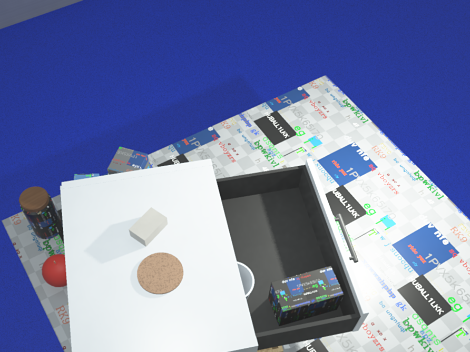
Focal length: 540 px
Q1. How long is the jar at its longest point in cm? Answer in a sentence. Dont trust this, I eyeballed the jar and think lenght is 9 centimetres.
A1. The span of the jar along its longest direction is 14 cm.

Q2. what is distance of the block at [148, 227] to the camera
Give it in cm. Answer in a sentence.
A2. Measured from the camera, the block at [148, 227] is 106.1 cm away.

